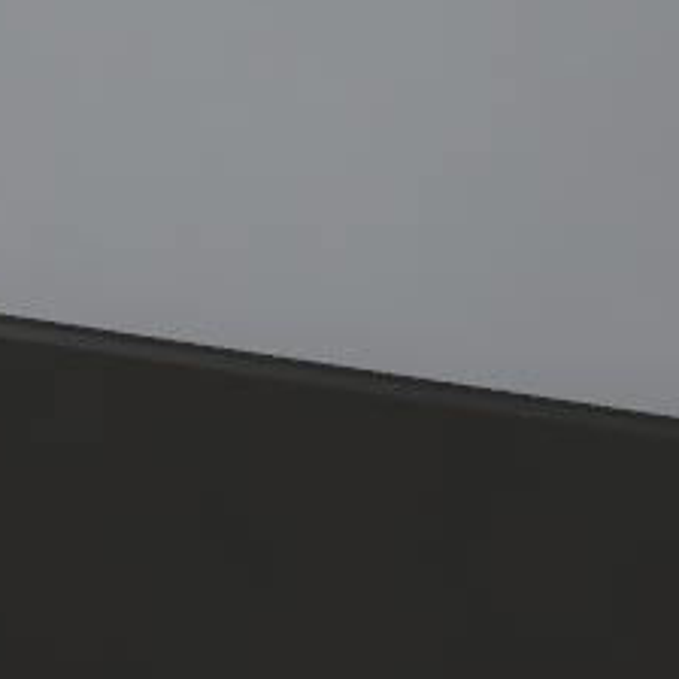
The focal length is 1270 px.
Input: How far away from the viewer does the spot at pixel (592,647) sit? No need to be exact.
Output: Roughly 20 centimeters.
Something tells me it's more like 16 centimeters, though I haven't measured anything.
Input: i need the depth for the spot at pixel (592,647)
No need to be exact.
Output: Roughly 20 centimeters.
